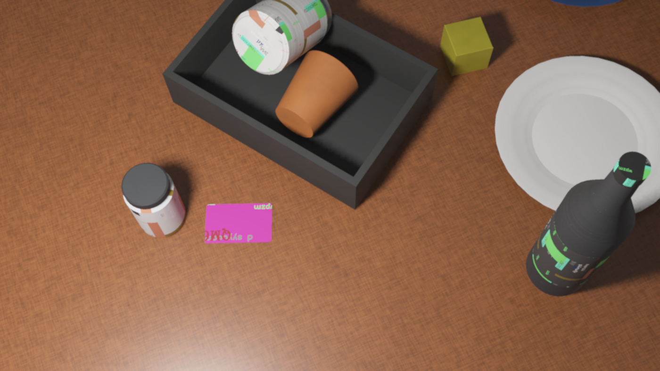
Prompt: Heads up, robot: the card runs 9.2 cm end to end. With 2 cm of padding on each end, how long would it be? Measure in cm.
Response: 13.2 cm

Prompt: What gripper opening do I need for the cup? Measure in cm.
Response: 7.7 cm

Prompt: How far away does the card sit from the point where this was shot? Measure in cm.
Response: 113.6 cm

